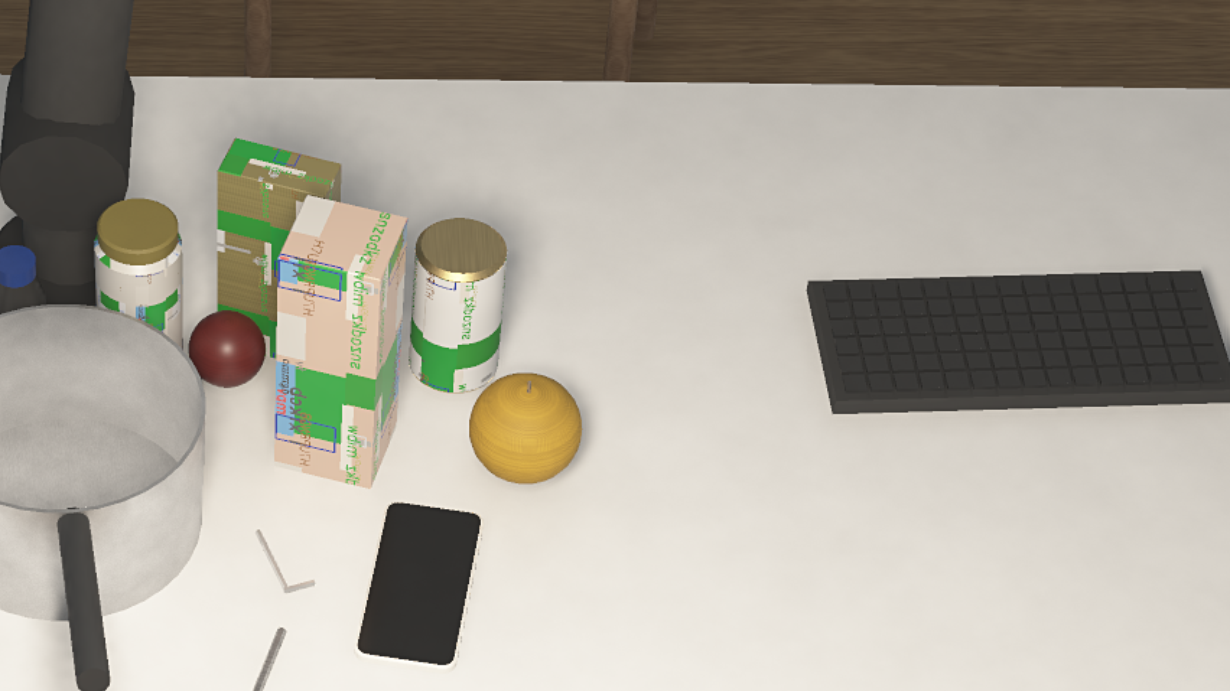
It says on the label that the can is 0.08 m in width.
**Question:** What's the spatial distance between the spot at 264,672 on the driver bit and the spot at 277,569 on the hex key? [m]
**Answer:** about 0.12 m

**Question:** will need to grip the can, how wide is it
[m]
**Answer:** 0.08 m

